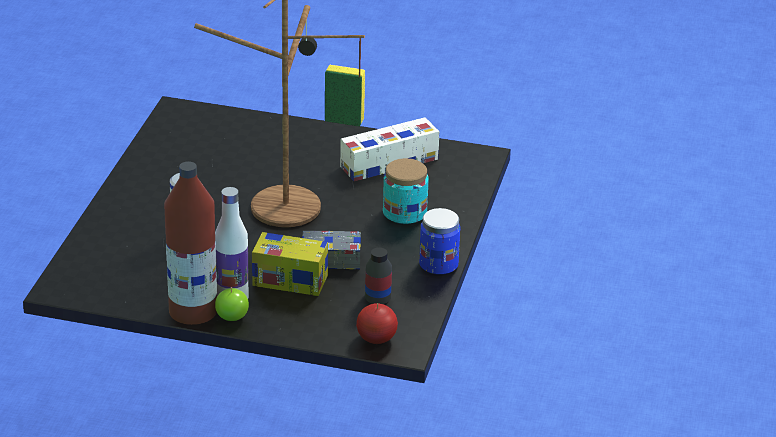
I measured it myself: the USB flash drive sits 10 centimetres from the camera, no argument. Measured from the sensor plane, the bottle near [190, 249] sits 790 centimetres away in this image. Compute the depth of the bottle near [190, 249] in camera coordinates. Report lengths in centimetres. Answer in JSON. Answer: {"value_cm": 790}
